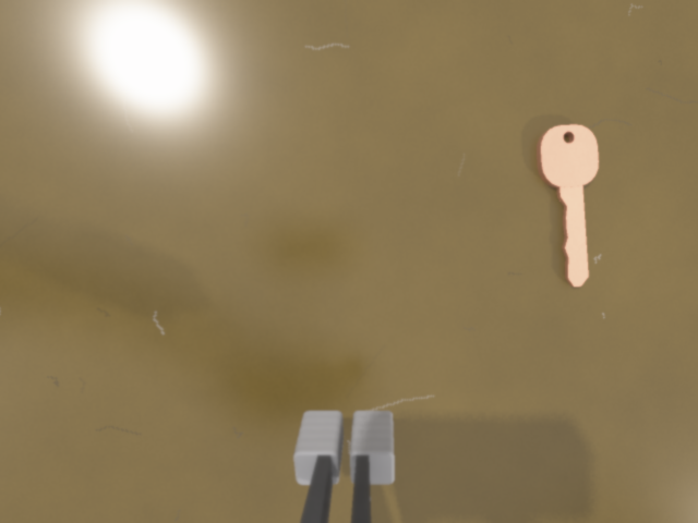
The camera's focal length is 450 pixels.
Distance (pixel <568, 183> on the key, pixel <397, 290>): 6.8cm
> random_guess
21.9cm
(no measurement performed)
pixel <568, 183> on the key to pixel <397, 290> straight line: 6.8cm
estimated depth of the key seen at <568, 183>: 14.7cm
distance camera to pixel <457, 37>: 14.6cm
